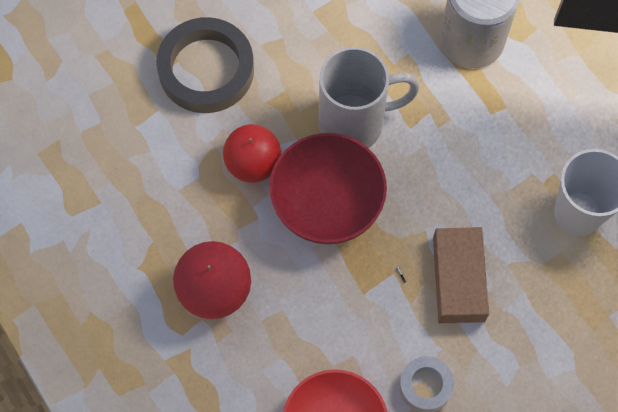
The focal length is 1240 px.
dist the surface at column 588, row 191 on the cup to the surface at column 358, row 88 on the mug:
0.27 m
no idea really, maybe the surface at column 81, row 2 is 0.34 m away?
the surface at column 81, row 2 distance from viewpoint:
1.41 m
